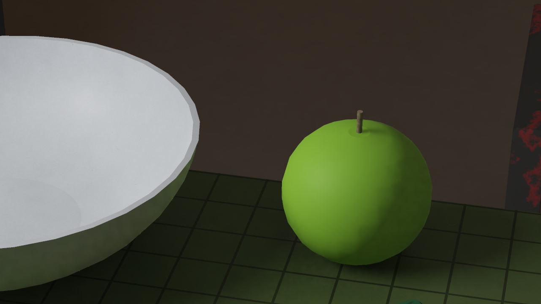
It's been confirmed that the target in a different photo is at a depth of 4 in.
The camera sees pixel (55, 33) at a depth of 104 in.
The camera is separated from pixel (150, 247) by 26 in.
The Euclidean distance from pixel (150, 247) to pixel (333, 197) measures 4 in.
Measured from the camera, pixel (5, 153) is 29 in away.
